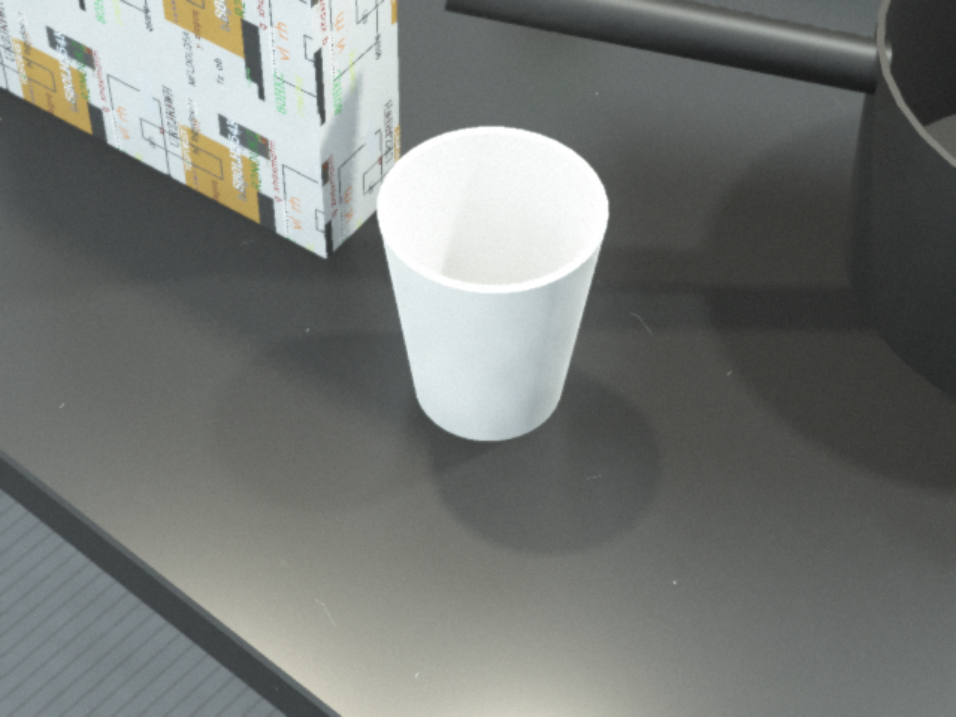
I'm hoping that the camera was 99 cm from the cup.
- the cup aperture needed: 7.6 cm
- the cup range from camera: 84.9 cm
